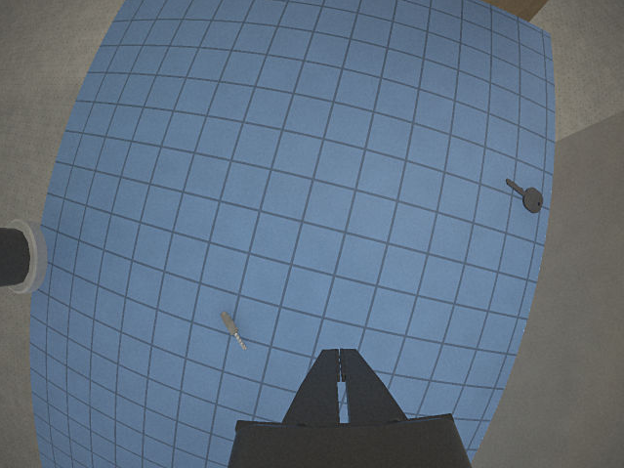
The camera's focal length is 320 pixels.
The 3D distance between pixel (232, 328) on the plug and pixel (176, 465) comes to 19.5 centimetres.
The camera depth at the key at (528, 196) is 27.3 centimetres.
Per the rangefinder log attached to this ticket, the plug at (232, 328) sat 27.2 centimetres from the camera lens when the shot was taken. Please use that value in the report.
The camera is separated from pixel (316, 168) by 28.3 centimetres.
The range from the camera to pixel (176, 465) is 27.6 centimetres.
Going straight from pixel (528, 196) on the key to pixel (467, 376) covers 18.8 centimetres.
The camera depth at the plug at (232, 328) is 27.2 centimetres.
